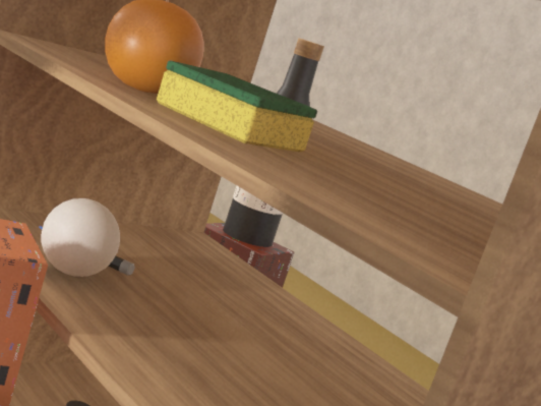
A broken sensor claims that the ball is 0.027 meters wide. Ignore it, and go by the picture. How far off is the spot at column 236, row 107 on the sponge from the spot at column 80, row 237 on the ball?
approximately 0.166 meters
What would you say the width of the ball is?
approximately 0.054 meters
